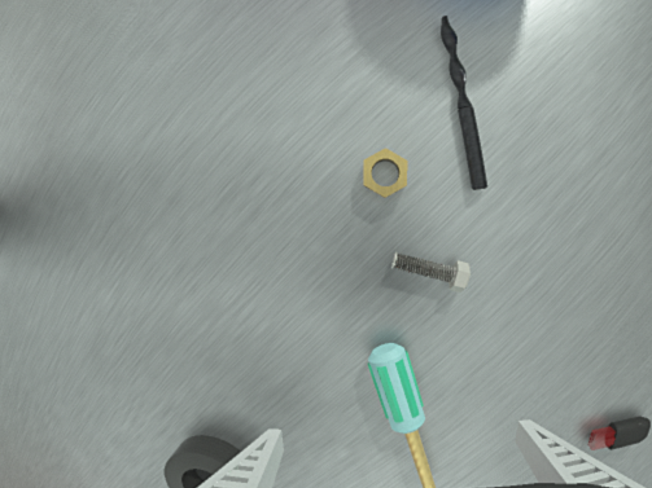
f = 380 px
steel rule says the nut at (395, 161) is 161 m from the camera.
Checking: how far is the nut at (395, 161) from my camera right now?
It looks closer to 161 millimeters, so I'd double-check that 161 m.
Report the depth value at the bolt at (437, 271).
164 millimeters from the camera.
